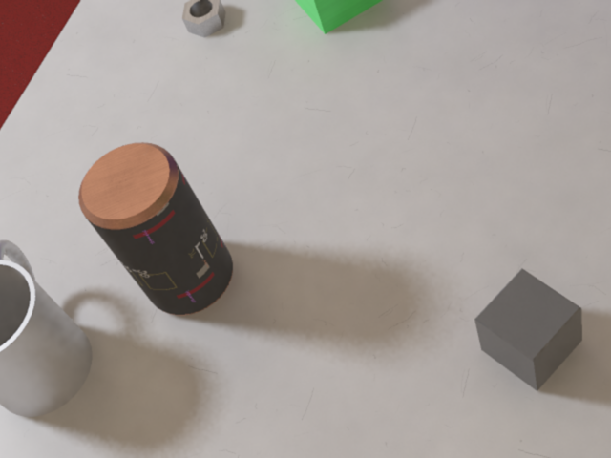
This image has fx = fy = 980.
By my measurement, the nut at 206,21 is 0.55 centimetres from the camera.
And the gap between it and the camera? I think there's been a mix-up: it looks like 83.9 centimetres, not 0.55 centimetres.
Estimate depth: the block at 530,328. About 58.1 centimetres from the camera.
